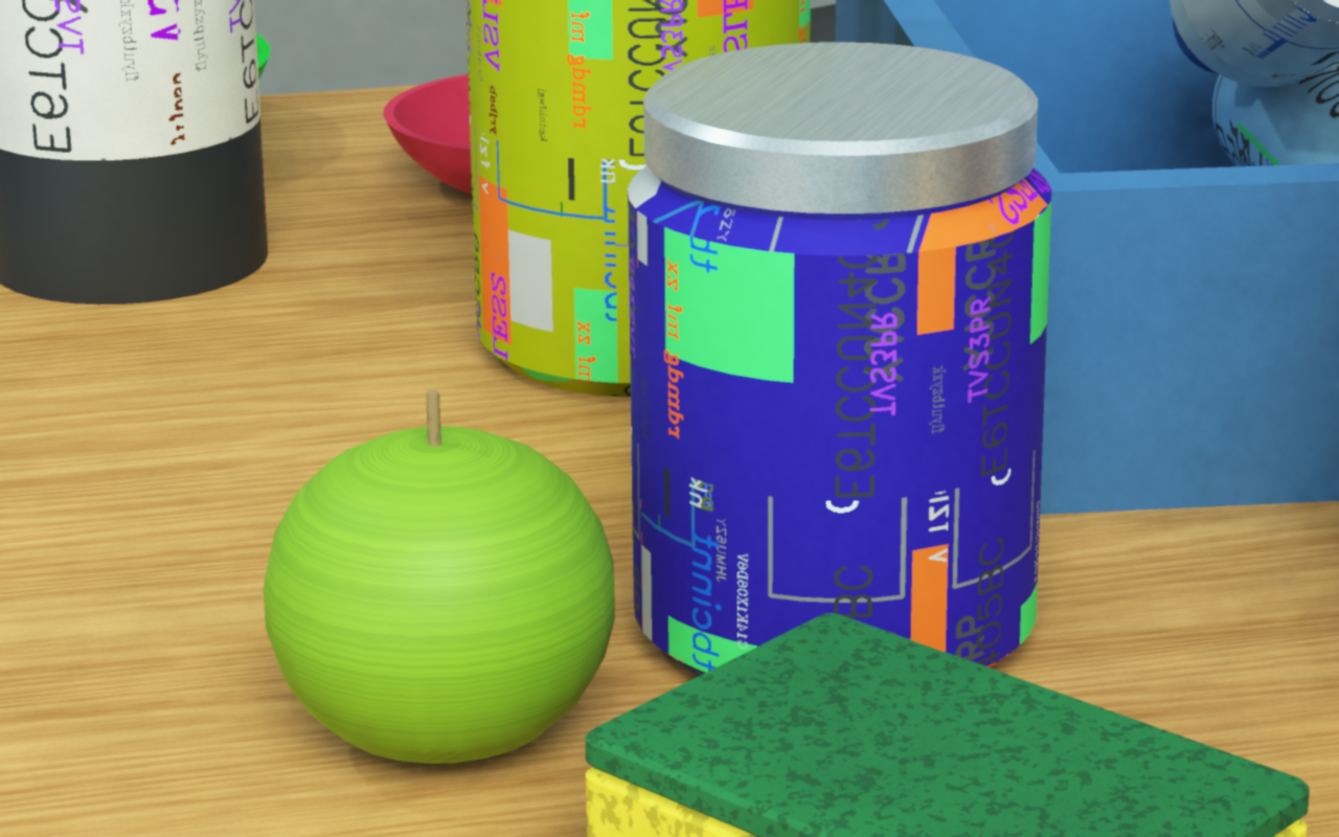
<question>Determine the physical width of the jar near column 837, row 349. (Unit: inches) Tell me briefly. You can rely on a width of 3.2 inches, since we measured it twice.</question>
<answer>3.2 inches</answer>
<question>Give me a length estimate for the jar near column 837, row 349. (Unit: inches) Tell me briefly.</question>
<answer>4.7 inches end to end.</answer>
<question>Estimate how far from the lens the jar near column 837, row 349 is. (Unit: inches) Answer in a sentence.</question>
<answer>The depth is 23.3 inches.</answer>
